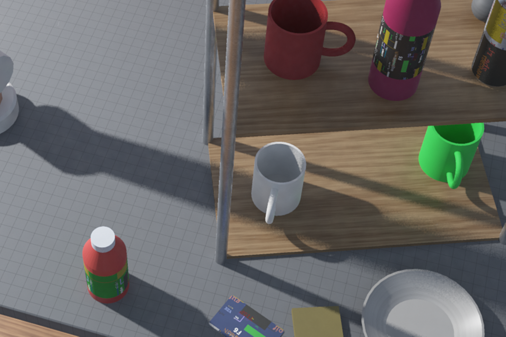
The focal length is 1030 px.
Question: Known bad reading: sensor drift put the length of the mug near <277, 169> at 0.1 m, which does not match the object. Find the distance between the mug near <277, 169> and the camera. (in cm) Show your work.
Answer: True size ≈ 10.4 cm
Endpoints: (274, 215), (282, 142)
Size in pixels = √((282 − 274)² + (215 − 142)²) = 73 px
Depth = focal length × true size ÷ size in pixels = 1030 × 10.4 ÷ 73 = 146.7 cm
